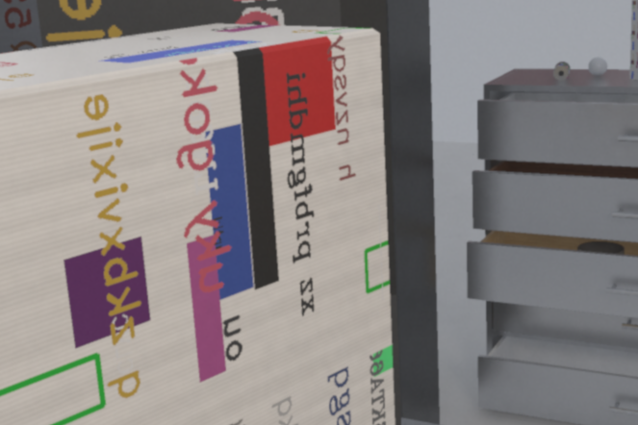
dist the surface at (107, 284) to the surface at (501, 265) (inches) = 77.8
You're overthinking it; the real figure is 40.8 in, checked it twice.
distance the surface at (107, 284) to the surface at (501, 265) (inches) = 40.8
